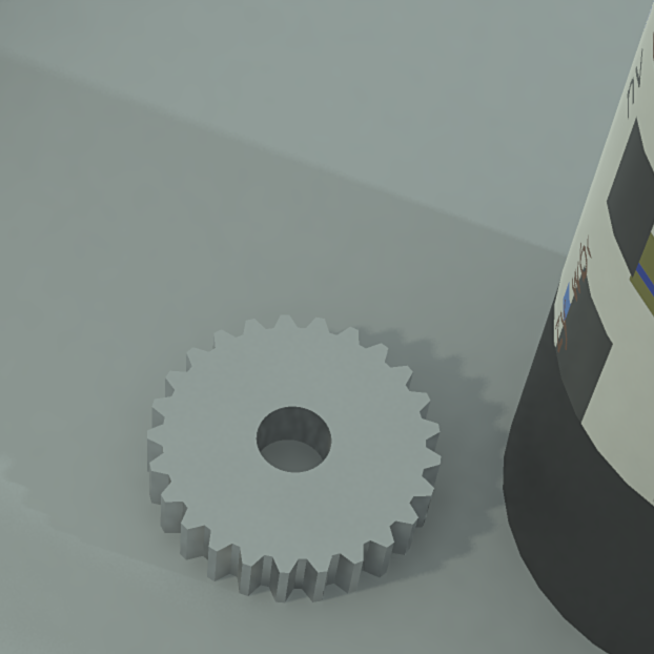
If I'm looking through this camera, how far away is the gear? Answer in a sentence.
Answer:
The range from the camera to the gear is 10.1 inches.
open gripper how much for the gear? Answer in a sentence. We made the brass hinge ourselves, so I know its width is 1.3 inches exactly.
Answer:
The physical width of the gear comes out to 1.6 inches.
